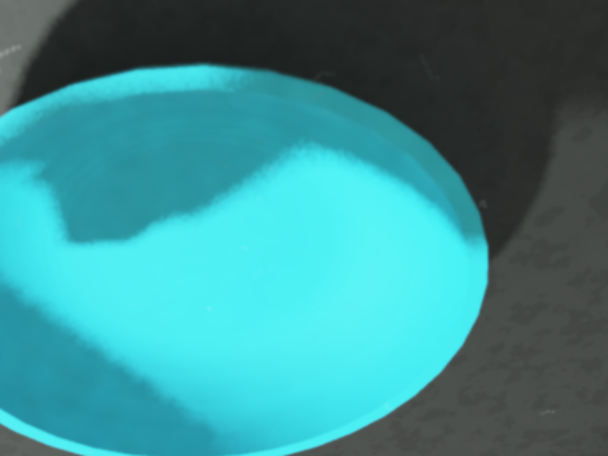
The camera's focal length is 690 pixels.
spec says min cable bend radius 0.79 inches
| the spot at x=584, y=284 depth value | 5.9 inches |
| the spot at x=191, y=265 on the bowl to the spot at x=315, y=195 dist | 1.1 inches |
